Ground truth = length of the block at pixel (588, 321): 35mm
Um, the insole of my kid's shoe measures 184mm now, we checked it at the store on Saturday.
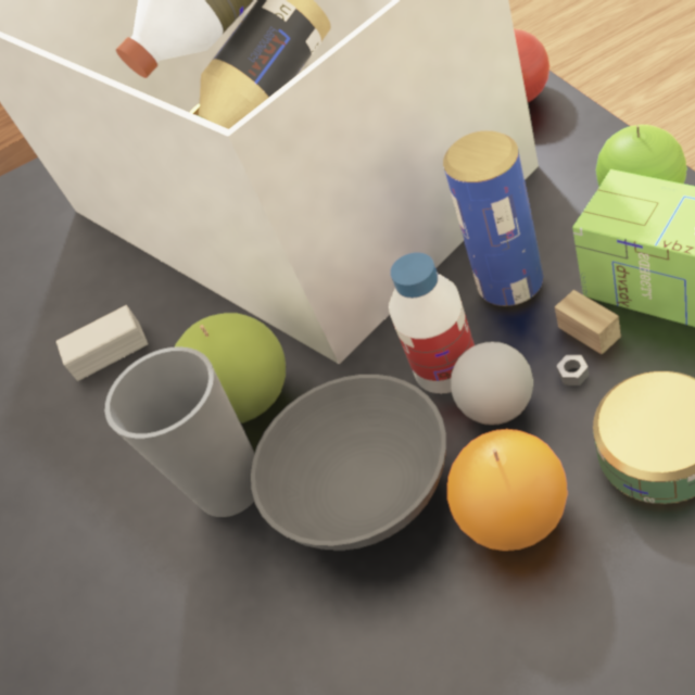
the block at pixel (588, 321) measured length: 35mm
